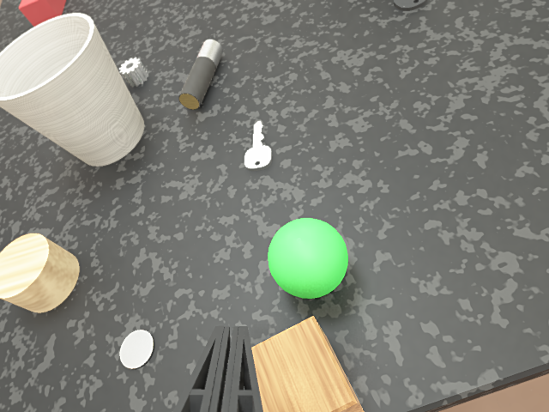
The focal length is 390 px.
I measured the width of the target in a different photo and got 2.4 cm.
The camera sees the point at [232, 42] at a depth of 35 cm.
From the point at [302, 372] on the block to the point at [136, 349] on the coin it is 11 cm.
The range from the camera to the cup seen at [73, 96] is 25 cm.
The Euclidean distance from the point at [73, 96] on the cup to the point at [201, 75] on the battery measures 10 cm.
